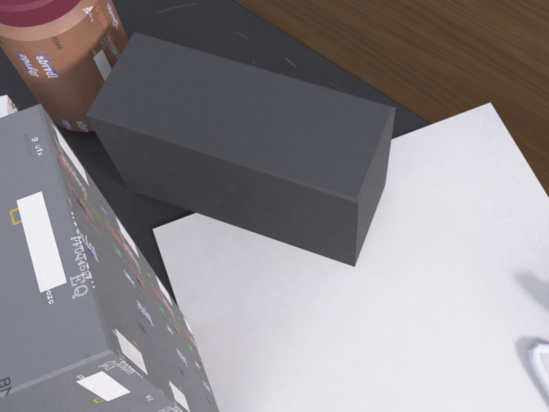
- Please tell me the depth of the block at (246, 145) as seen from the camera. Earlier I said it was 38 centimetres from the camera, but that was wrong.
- ~32.4 centimetres
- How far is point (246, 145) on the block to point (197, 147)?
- ~2.2 centimetres
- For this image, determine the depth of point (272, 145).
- ~32.4 centimetres
